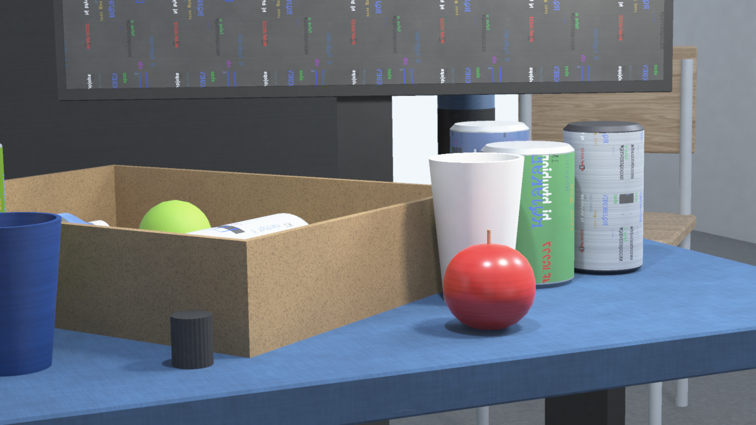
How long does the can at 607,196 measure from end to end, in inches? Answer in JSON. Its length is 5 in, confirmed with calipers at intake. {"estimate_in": 5}
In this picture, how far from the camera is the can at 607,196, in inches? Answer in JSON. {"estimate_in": 45}
